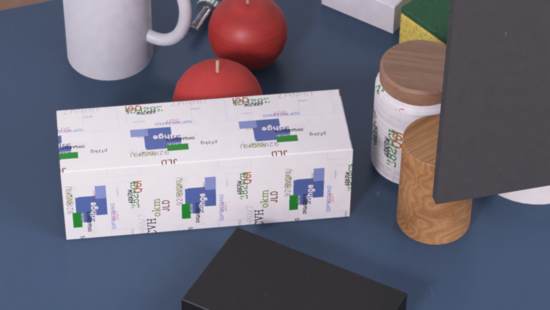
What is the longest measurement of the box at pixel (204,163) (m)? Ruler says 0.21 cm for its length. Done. About 0.21 m, going by the photo. Is 0.21 cm a typo?
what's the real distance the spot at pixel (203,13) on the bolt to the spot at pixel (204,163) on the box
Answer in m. 0.24 m.
